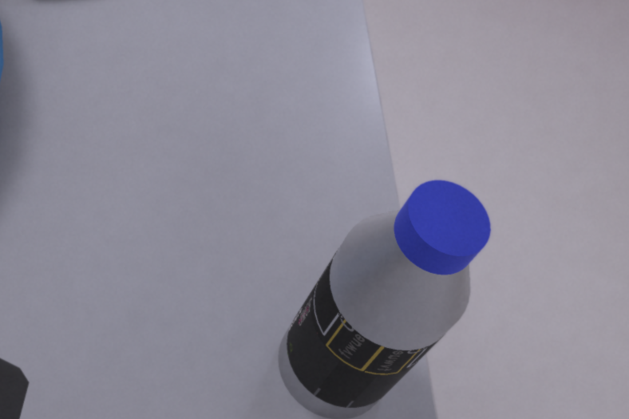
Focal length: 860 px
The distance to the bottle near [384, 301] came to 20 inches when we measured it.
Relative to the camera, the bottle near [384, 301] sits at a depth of 20 inches.
